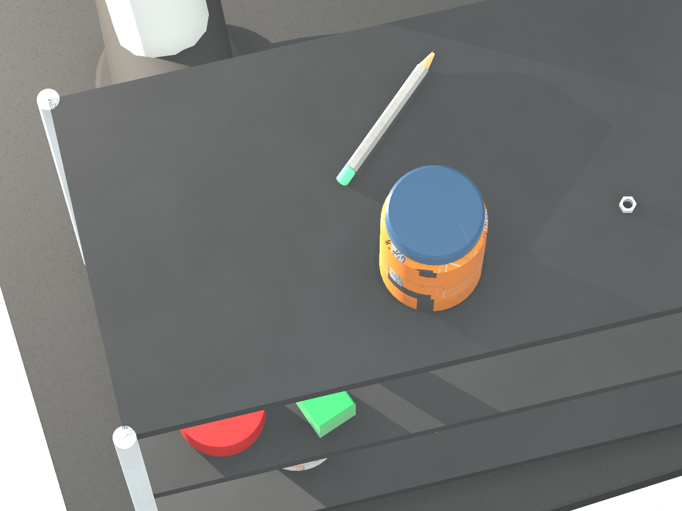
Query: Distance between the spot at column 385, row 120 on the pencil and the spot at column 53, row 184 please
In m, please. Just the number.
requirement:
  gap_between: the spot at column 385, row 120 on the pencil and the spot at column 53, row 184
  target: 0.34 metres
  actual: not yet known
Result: 0.44
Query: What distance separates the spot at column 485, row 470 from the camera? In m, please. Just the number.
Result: 2.18
